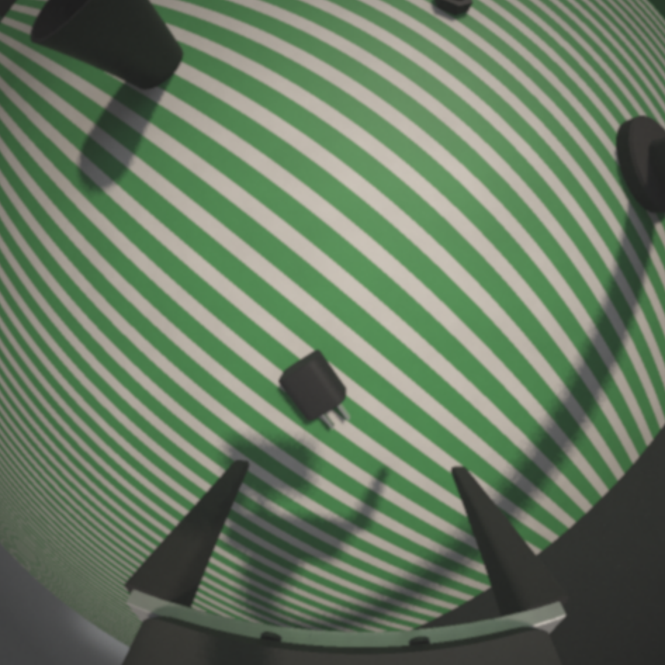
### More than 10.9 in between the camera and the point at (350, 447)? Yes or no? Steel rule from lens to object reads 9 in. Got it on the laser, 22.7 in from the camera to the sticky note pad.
No.

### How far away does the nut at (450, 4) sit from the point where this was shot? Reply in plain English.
Depth: 5.4 in.

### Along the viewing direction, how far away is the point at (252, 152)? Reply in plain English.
7.3 in.

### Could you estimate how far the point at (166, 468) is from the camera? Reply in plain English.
The camera is 9.7 in from the point at (166, 468).

